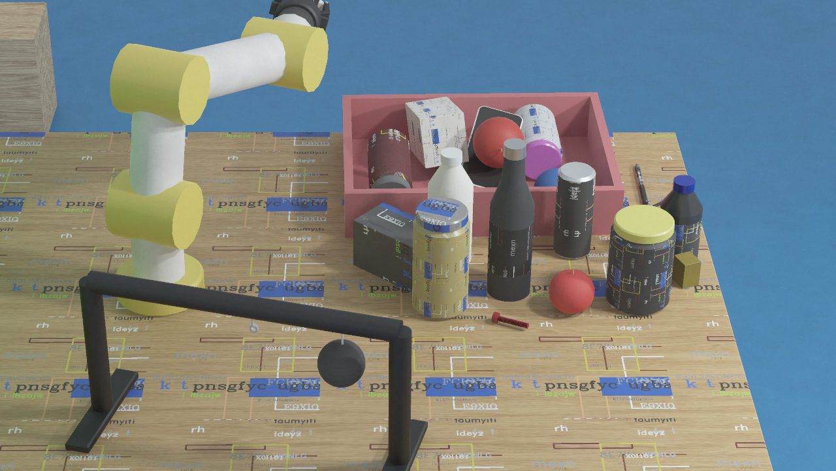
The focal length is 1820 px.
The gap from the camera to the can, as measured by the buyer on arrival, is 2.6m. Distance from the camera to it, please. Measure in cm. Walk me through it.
Depth = 260.0 cm, as given
Answer: 260.0 cm
